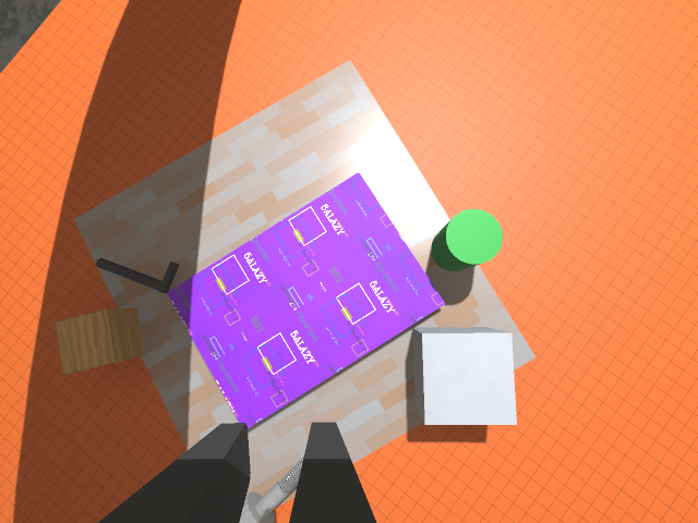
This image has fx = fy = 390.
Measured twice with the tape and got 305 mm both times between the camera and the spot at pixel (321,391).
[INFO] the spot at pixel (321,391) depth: 305 mm.
